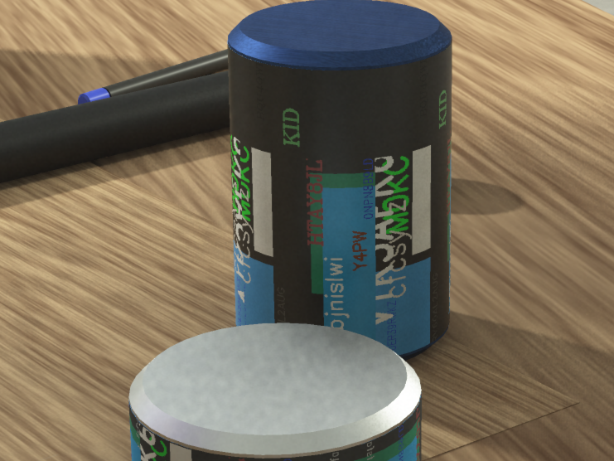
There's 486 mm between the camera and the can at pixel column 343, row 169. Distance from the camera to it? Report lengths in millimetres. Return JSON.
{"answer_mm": 486}
